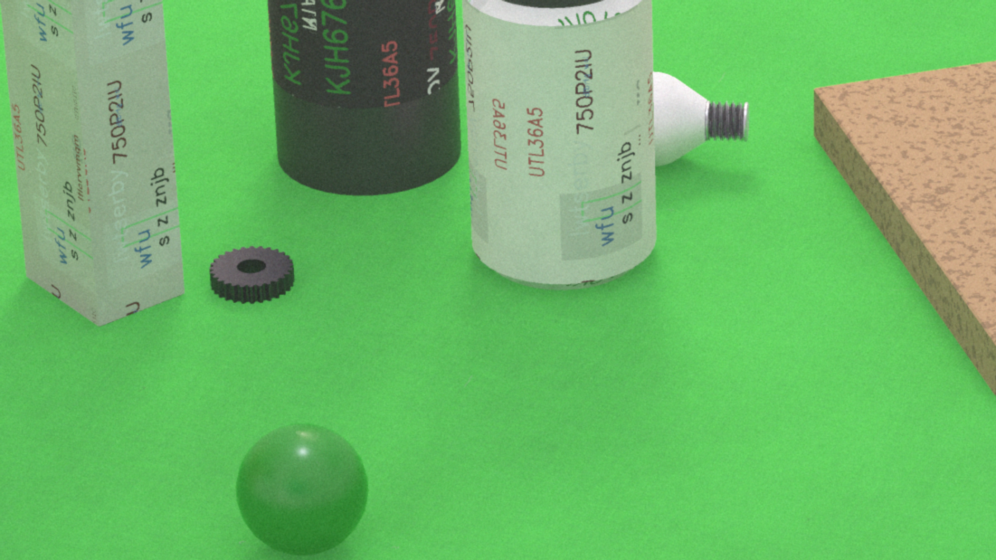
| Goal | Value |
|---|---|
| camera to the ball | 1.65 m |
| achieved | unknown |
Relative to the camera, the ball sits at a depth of 1.67 m.
